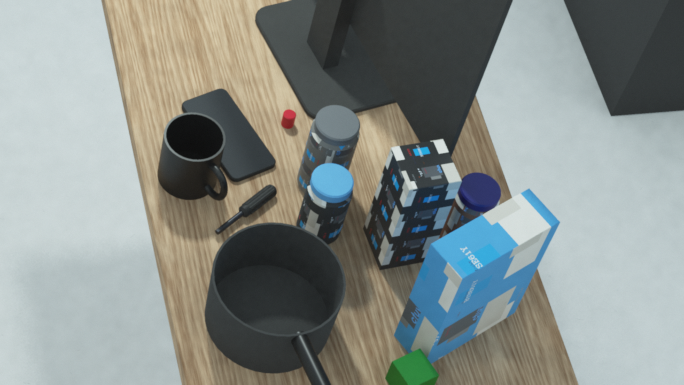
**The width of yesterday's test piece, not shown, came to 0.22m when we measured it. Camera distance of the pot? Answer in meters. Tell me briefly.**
Estimated at 2.21m.

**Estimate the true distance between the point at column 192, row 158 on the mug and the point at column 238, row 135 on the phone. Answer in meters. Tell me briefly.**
I get 0.08m.

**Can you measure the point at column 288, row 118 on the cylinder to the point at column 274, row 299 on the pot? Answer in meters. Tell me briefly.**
~0.29m

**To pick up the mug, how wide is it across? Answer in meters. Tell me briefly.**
About 0.08m across.

